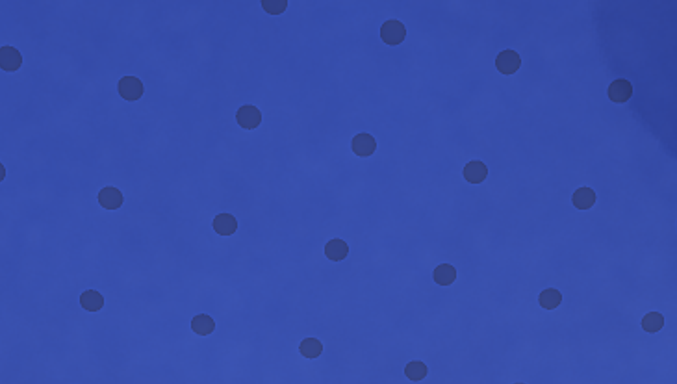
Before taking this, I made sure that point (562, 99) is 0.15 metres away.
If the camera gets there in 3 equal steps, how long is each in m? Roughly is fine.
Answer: 0.05
